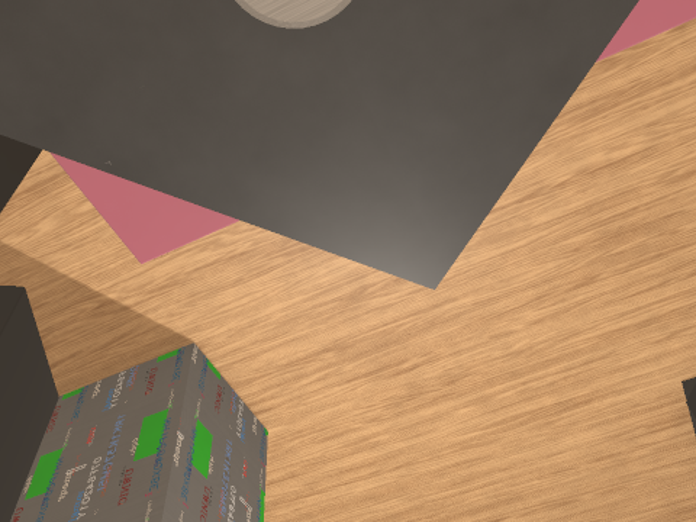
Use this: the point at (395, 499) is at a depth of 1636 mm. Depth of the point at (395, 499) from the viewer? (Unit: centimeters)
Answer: 163.6 cm
